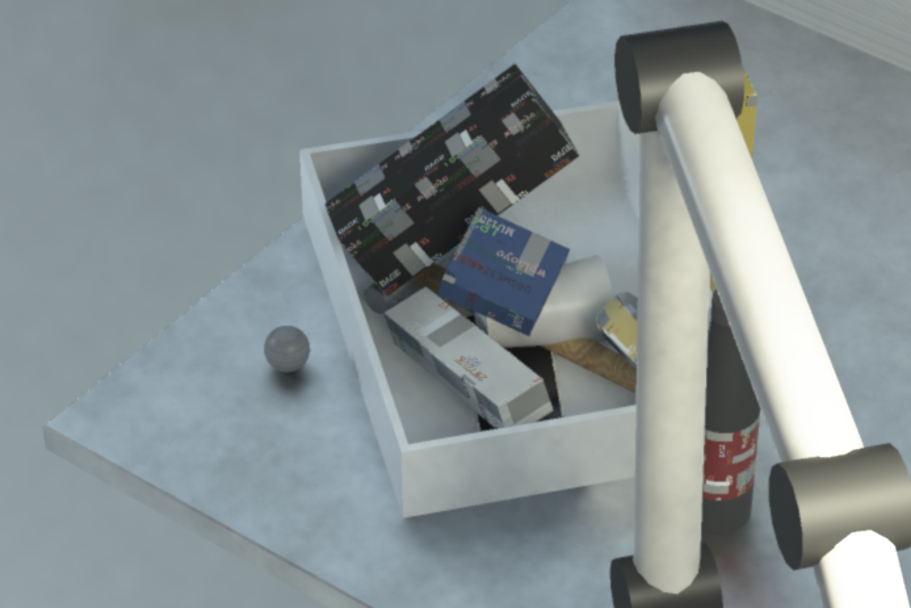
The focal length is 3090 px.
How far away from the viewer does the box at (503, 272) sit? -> 261 centimetres
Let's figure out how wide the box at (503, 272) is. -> 9 centimetres
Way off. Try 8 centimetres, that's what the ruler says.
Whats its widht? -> 8 centimetres
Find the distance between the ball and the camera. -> 247 centimetres
